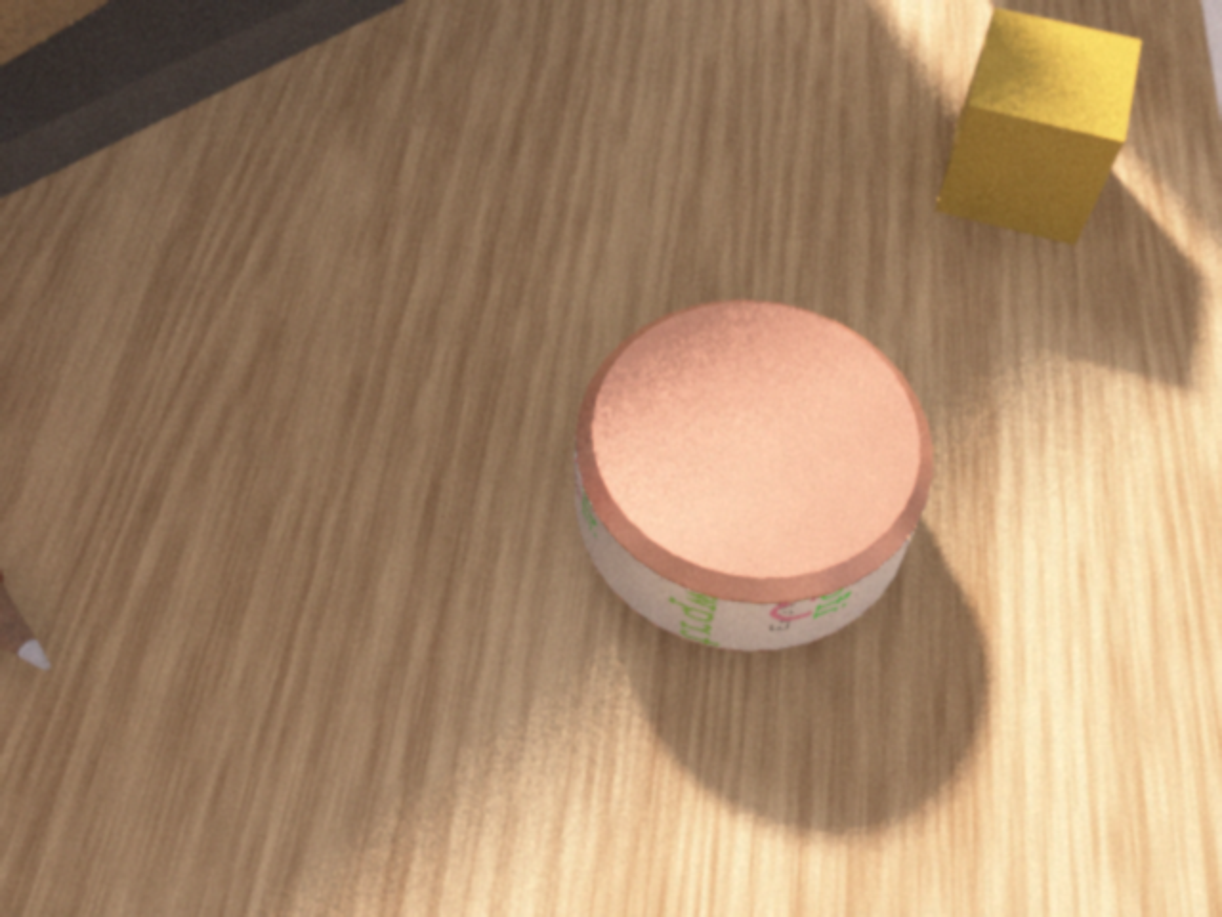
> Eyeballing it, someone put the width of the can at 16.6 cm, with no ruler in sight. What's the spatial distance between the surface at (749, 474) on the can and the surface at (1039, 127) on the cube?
13.7 cm
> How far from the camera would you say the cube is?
36.3 cm
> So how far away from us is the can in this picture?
30.9 cm
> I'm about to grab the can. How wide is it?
8.3 cm
